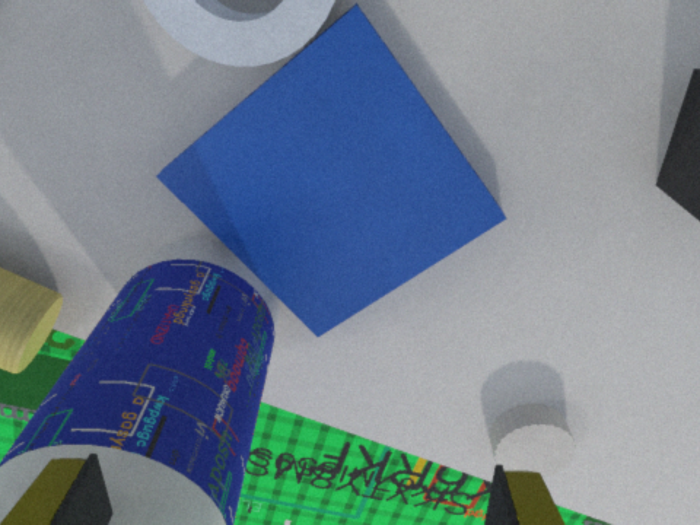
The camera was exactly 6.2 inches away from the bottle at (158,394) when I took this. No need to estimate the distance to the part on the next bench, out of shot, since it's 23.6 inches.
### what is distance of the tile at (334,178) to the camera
8.3 inches.

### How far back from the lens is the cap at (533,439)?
10.7 inches.

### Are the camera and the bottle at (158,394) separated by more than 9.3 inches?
No.

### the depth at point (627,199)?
8.8 inches.

